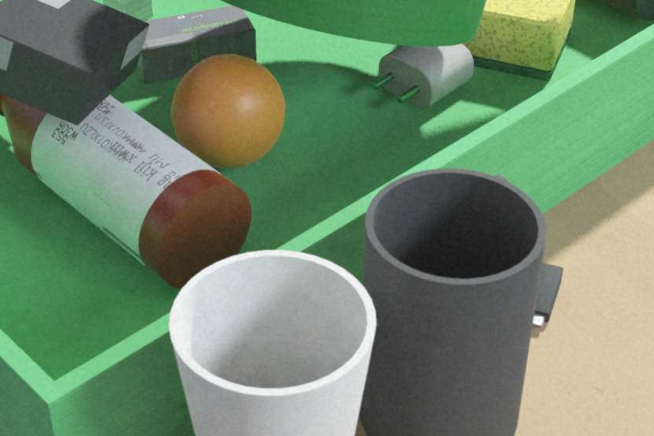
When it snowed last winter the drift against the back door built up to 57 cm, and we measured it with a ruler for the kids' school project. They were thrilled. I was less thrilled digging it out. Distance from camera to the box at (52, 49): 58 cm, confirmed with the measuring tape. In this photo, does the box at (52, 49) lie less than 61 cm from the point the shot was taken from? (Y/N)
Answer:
Y
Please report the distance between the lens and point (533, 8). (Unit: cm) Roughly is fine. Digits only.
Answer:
71
